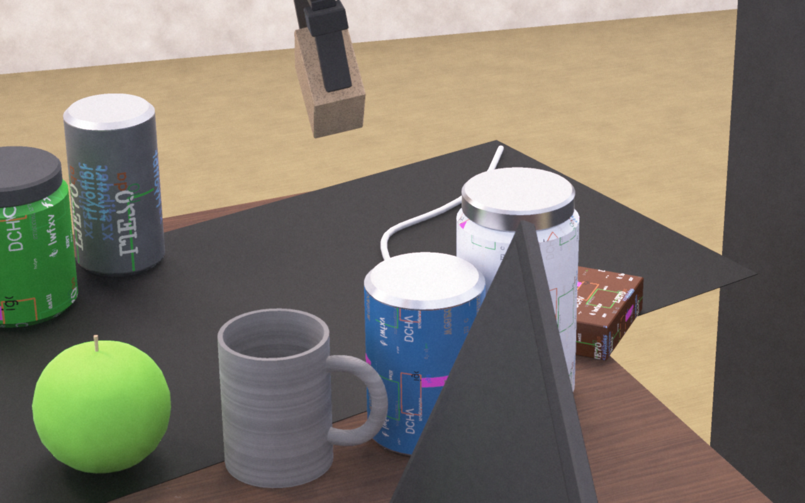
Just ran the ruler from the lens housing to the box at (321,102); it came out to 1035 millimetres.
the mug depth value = 981 millimetres
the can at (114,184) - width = 54 millimetres
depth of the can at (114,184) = 1194 millimetres
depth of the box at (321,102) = 1035 millimetres
